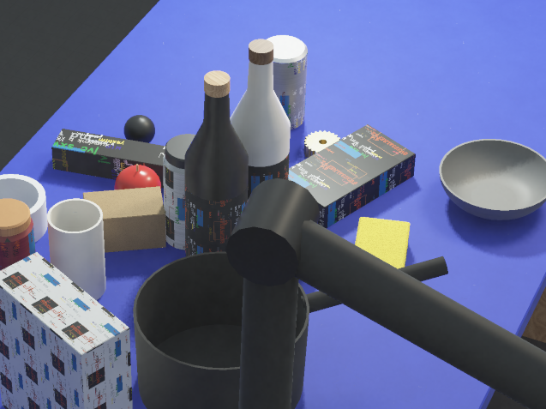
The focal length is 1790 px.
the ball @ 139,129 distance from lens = 2.44 m.
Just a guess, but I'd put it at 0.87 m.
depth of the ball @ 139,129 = 2.44 m.
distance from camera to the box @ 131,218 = 2.26 m.
